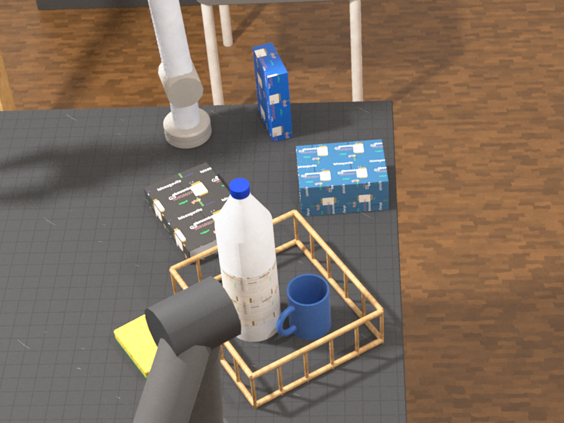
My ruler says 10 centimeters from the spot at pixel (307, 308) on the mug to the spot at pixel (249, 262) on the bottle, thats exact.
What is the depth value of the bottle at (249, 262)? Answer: 147 centimeters
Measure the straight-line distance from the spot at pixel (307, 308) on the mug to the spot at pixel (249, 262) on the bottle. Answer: 10 centimeters
